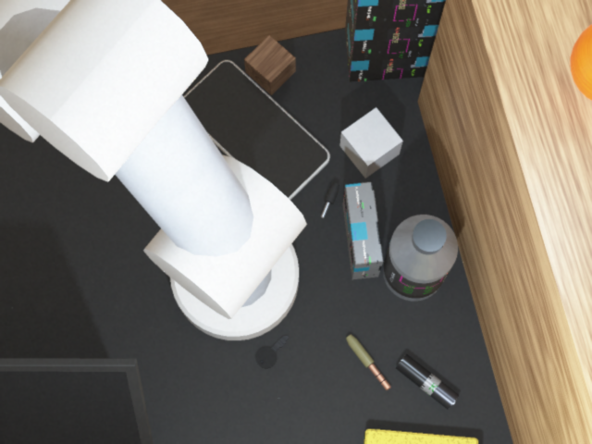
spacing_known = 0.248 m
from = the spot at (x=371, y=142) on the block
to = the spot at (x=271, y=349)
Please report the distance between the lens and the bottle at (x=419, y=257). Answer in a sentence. Measured from the camera, the bottle at (x=419, y=257) is 1.134 m away.
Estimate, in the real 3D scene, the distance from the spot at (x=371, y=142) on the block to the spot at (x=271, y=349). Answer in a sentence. As the crow flies, the spot at (x=371, y=142) on the block to the spot at (x=271, y=349) is 0.248 m.
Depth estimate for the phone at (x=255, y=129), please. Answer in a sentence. In camera coordinates, the phone at (x=255, y=129) has a depth of 1.305 m.
